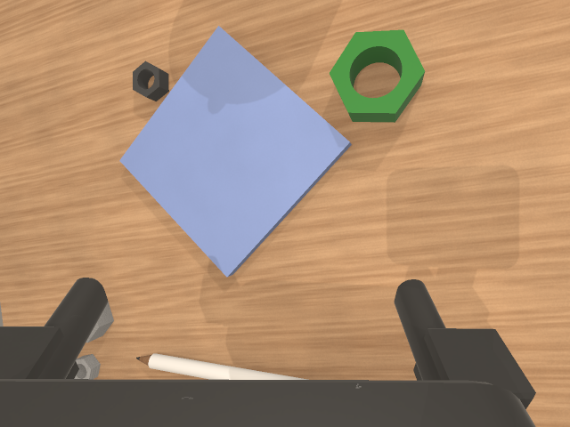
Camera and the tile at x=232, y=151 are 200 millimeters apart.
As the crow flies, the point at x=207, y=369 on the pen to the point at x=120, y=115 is 169 millimeters.
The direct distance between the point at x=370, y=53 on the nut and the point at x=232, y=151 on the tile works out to 87 millimeters.
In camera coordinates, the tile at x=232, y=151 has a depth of 200 millimeters.
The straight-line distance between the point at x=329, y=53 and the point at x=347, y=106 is 41 millimeters.
